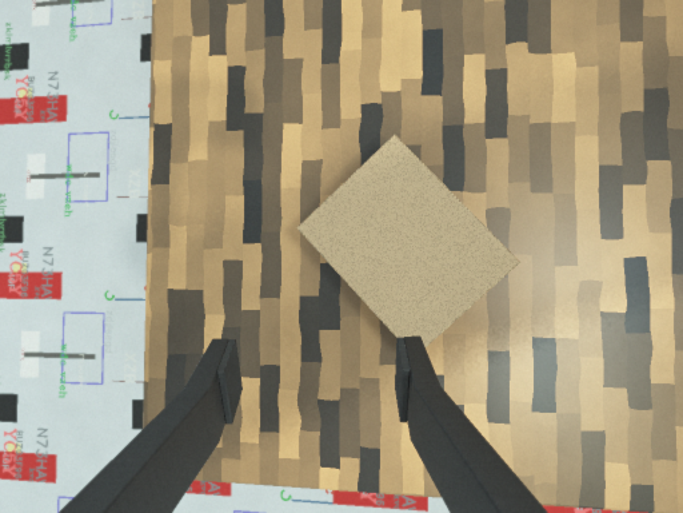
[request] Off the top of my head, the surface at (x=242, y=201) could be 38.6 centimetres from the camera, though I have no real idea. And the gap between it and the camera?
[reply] 31 centimetres
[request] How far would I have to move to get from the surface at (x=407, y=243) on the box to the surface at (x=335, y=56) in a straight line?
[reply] 14 centimetres
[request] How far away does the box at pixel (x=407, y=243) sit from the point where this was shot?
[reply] 26.2 centimetres
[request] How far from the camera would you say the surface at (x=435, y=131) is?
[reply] 29.4 centimetres
